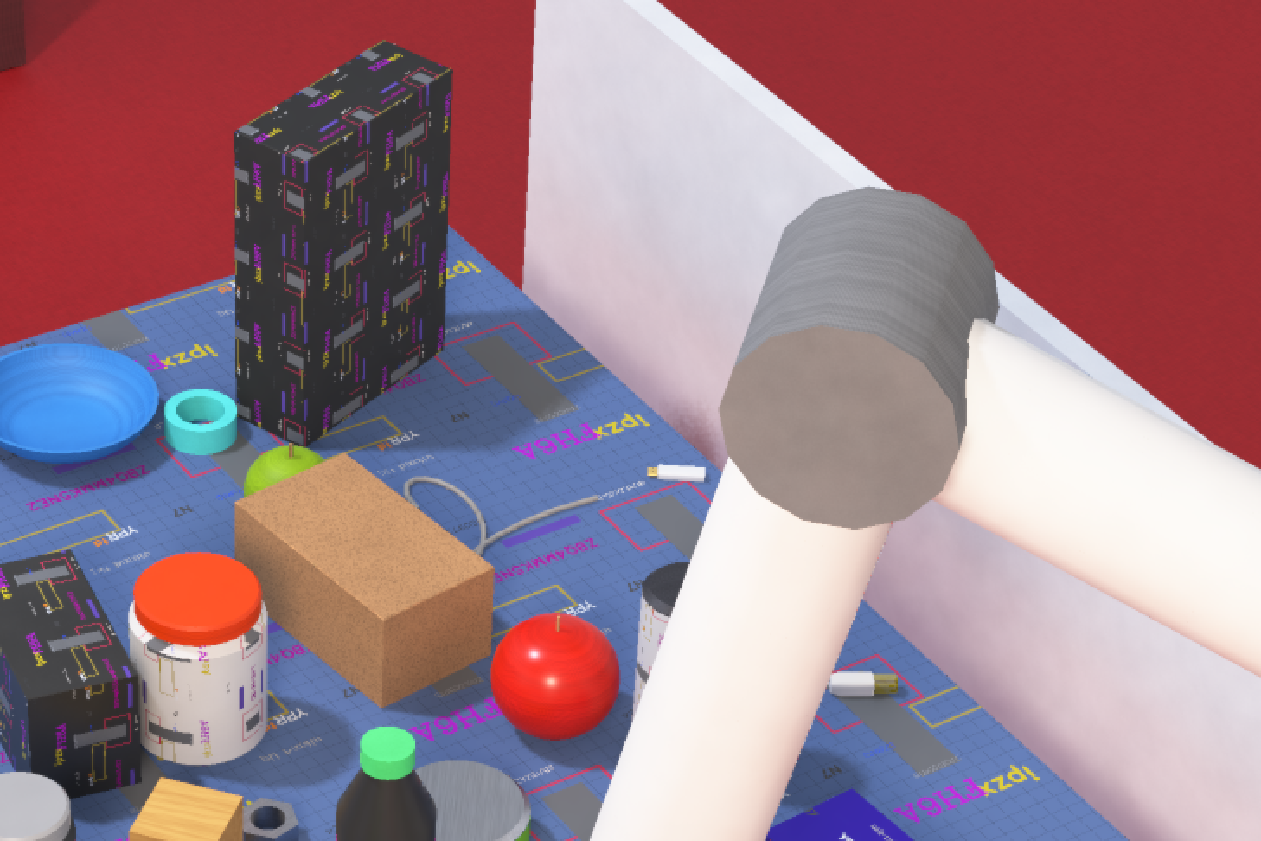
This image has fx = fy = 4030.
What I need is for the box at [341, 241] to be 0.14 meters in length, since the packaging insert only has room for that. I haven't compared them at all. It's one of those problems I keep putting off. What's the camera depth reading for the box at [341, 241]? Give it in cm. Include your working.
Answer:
Actual span ≈ 24.0 cm
Edge pixels: (333, 425), (344, 64)
Span in the image = √((344 - 333)² + (425 - 64)²) = 361 px
Distance from the camera = focal length × actual span / span in the image = 4030 × 24.0 / 361 = 267.9 cm
